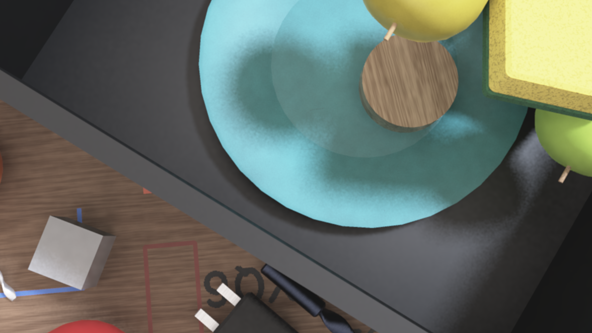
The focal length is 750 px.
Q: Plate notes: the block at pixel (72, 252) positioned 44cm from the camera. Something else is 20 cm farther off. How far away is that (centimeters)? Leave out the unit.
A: 64
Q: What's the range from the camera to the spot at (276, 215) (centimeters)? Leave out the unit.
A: 47.4
